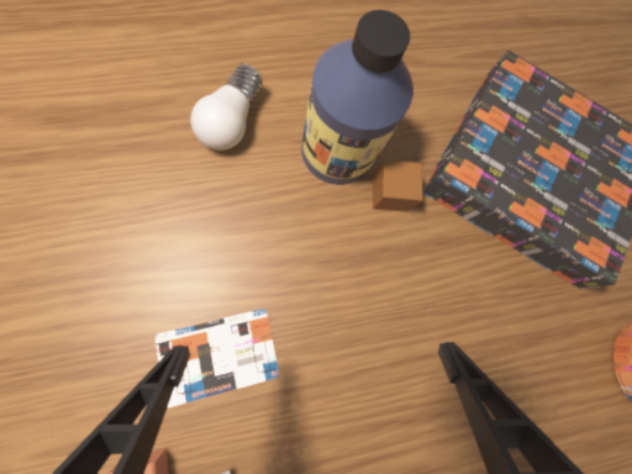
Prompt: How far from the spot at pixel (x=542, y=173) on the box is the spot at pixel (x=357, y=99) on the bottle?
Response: approx. 0.195 m

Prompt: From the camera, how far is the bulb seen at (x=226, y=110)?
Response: approx. 0.271 m

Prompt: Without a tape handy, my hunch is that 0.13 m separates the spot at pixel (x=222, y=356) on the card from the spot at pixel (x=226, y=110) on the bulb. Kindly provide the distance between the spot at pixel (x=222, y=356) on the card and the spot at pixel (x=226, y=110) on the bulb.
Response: approx. 0.191 m

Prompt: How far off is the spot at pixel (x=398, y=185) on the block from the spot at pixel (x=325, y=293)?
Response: approx. 0.107 m

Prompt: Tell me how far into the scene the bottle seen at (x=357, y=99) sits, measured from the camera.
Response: approx. 0.21 m

